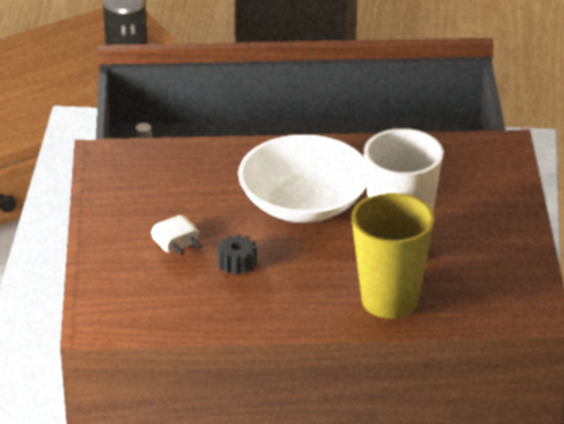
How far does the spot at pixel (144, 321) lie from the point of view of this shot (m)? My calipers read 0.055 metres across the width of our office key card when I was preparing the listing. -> Roughly 1.97 metres.
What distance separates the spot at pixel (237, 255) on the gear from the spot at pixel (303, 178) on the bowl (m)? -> Around 0.15 metres.
